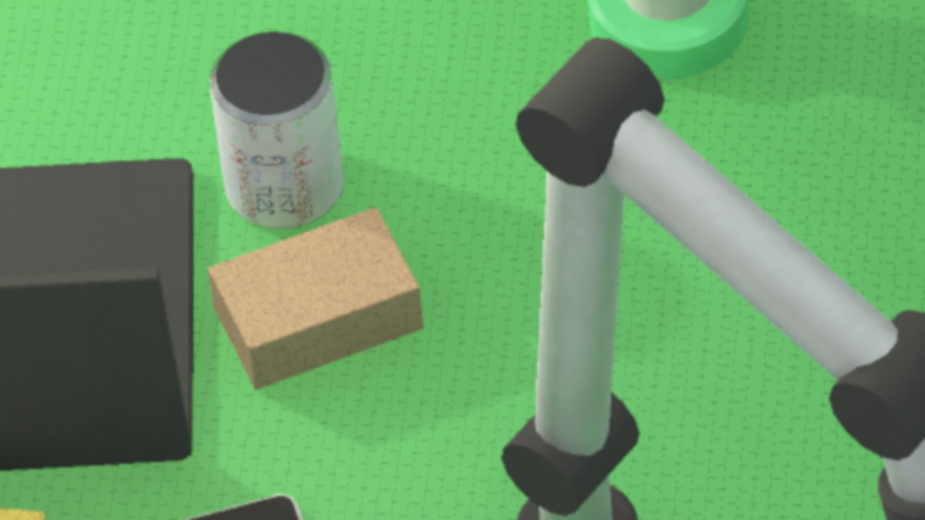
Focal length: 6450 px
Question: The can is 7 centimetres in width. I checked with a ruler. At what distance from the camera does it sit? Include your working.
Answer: Actual size ≈ 7.0 cm, as given
Endpoints: (219, 138), (335, 121)
Size in the image = √((335 − 219)² + (138 − 121)²) = 117 px
Depth = focal length × actual size / size in the image = 6450 × 7.0 / 117 = 385.9 cm
